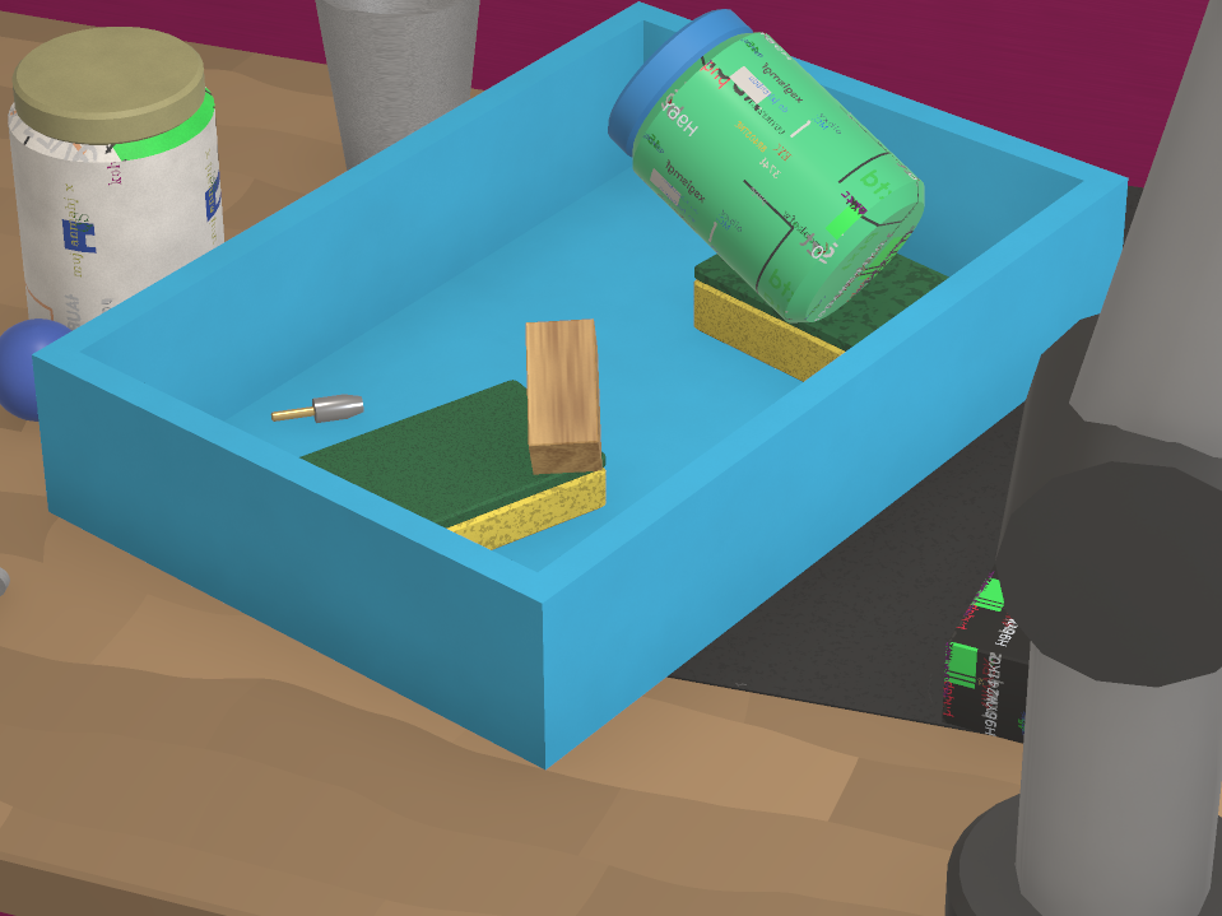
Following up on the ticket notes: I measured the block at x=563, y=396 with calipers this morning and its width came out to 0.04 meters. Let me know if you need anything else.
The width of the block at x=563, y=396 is 0.04 meters.
